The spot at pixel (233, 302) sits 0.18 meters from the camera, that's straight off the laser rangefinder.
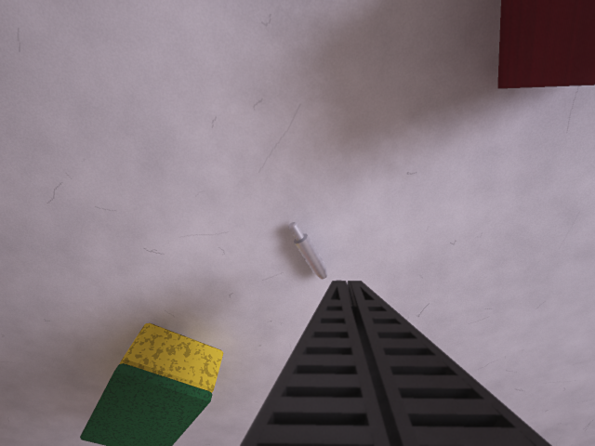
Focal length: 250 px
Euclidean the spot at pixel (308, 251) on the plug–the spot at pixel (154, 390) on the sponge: 0.14 meters
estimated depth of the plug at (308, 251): 0.15 meters
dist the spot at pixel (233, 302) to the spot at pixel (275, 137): 0.12 meters
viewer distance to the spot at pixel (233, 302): 0.18 meters
